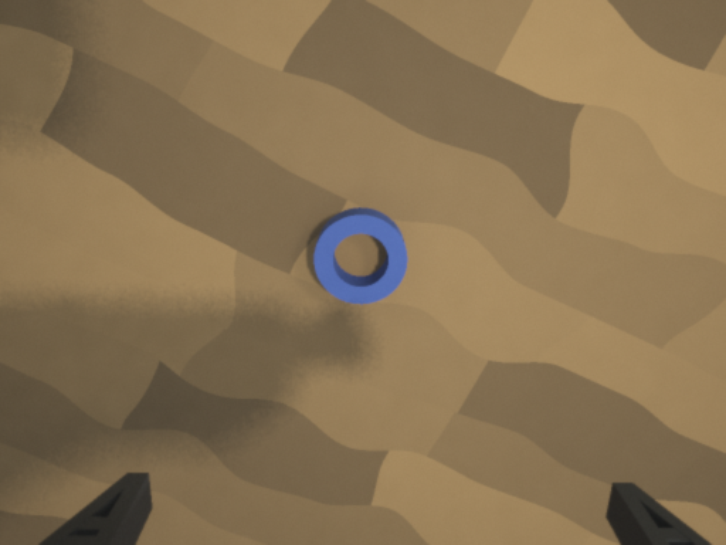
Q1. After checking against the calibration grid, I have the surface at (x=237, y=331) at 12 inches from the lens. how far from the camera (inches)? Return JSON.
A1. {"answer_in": 12}

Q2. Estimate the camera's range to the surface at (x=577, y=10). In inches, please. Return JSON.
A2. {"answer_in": 10.1}

